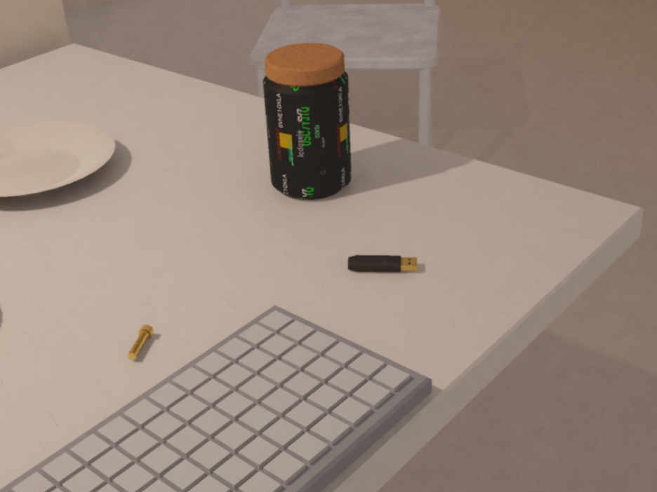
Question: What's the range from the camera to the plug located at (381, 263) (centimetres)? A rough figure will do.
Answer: 68 centimetres.

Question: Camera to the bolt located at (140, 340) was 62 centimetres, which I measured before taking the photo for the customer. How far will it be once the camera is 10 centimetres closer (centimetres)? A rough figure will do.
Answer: 52 centimetres.

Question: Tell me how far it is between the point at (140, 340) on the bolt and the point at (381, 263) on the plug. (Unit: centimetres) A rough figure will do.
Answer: 19 centimetres.

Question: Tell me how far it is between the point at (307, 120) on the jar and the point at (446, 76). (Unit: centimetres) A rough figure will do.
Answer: 260 centimetres.

